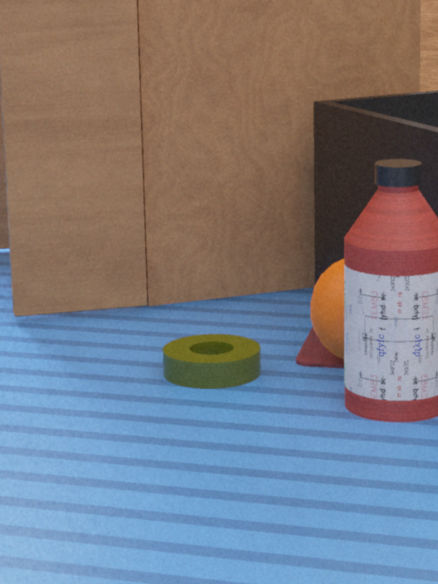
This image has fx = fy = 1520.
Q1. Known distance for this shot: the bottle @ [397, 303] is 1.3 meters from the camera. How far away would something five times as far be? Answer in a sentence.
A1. That comes to 6.5 meters.

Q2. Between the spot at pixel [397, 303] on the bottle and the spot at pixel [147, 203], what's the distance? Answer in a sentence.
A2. The direct distance between the spot at pixel [397, 303] on the bottle and the spot at pixel [147, 203] works out to 0.447 meters.

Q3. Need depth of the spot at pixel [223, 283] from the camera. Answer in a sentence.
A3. Seen from the camera, the spot at pixel [223, 283] lies at a depth of 1.719 meters.

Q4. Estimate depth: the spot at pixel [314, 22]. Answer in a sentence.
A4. Along the camera's viewing axis, the spot at pixel [314, 22] is 1.68 meters out.

